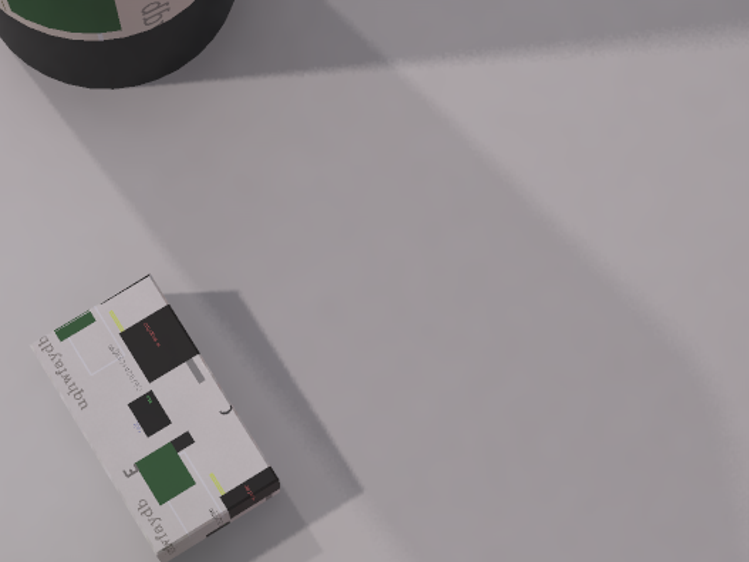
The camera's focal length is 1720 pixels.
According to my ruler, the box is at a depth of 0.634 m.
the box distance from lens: 0.634 m.
